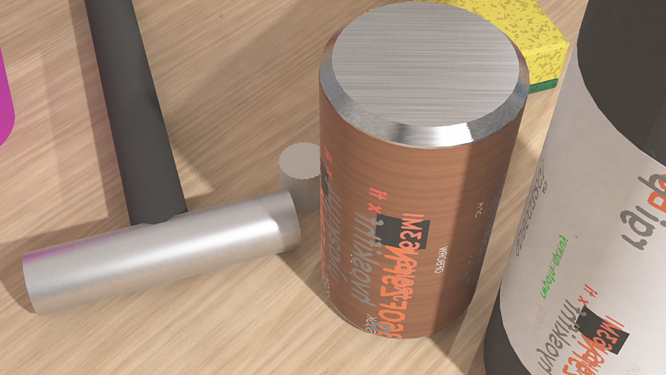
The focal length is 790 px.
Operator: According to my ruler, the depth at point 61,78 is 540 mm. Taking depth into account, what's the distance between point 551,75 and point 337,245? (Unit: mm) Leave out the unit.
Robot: 230
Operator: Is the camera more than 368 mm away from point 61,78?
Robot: yes
